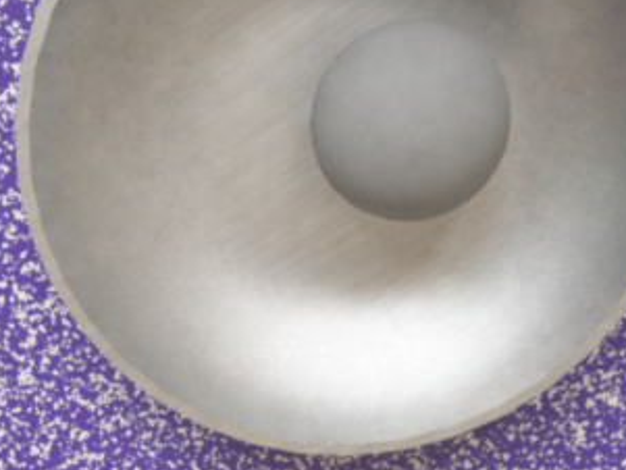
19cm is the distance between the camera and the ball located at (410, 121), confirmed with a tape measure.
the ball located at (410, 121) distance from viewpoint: 19cm
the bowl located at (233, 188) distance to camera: 24cm
